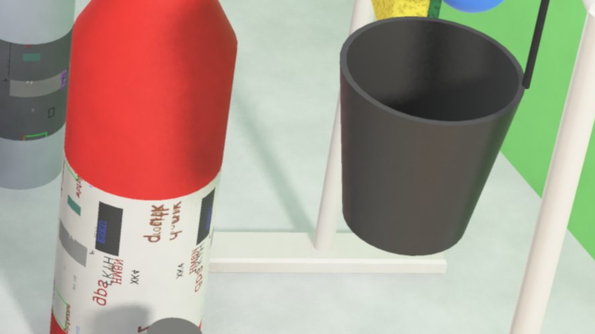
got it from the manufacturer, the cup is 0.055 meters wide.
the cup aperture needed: 0.055 meters
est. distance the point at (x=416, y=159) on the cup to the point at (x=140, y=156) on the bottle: 0.204 meters
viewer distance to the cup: 0.708 meters
